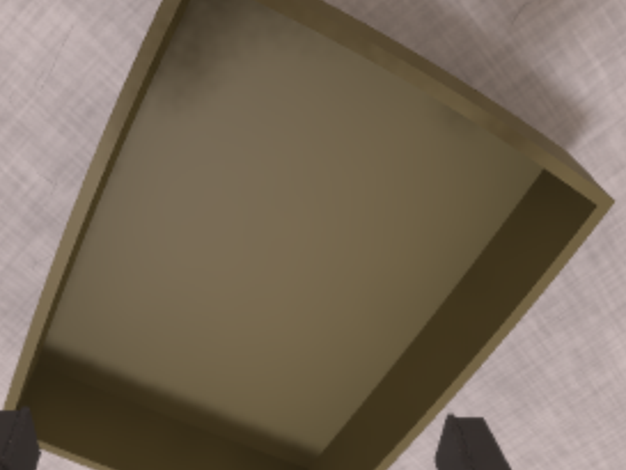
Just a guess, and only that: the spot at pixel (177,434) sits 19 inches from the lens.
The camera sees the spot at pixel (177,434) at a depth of 9.8 inches.
